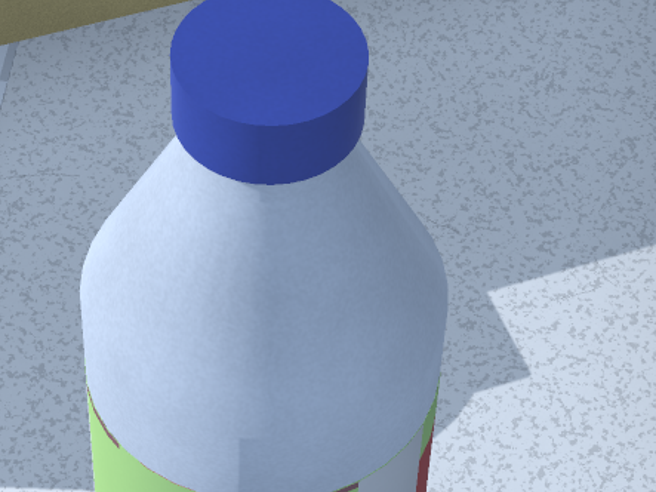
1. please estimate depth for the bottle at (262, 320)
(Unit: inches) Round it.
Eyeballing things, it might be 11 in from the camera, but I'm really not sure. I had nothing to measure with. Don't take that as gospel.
approx. 14 in
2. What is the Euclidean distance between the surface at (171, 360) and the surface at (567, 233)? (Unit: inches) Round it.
approx. 9 in
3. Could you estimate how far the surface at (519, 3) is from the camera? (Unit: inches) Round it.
approx. 24 in
